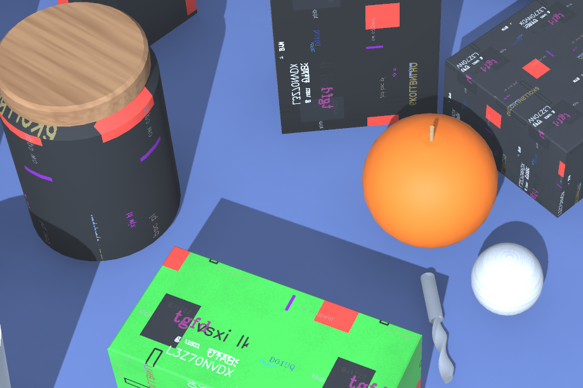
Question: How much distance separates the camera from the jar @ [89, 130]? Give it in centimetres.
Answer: The depth is 71.4 centimeters.

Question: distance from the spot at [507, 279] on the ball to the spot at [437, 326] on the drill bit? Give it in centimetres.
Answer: Somewhere around 4.9 centimeters.

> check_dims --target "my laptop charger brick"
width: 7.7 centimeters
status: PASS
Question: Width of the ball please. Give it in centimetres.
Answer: About 3.9 centimeters across.

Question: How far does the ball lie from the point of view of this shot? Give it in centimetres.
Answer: About 74.5 centimeters from the camera.

